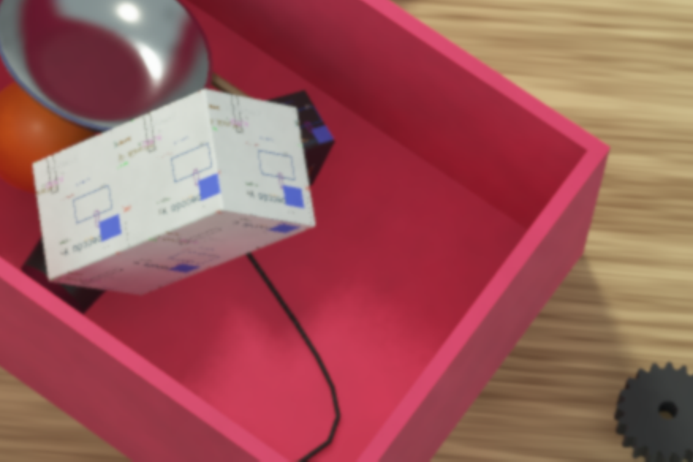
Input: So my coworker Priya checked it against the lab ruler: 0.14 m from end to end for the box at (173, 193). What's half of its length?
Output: That comes to 0.07 m.
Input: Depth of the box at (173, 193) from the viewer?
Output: The camera is 2.05 m from the box at (173, 193).
